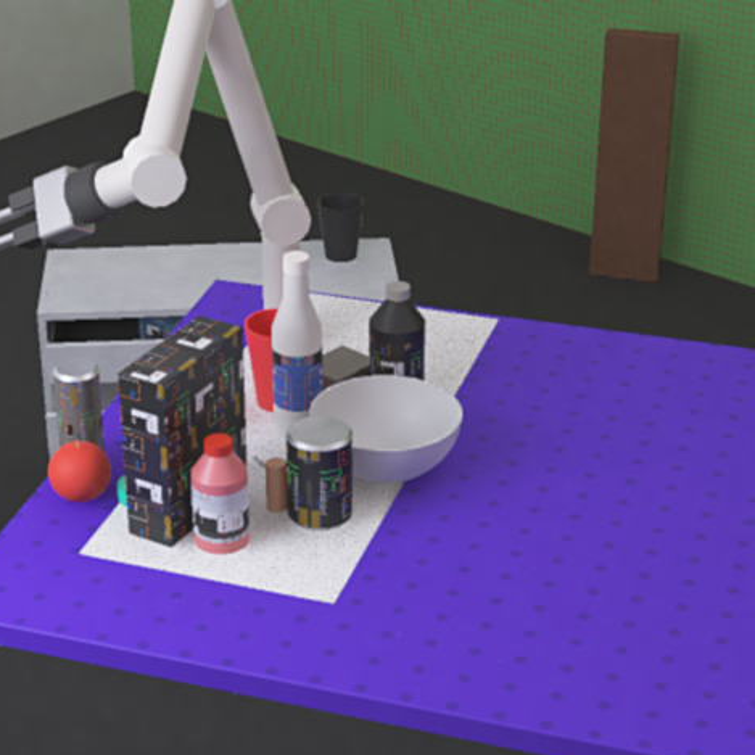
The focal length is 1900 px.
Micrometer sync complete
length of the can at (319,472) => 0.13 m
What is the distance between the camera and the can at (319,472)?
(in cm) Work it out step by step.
True size = 13.0 cm, as given
Edge pixels: (319, 416), (319, 530)
Size in the image = 530 - 416 = 114 px
Depth = focal length * true size / size in the image = 1900 * 13.0 / 114 = 216.7 cm
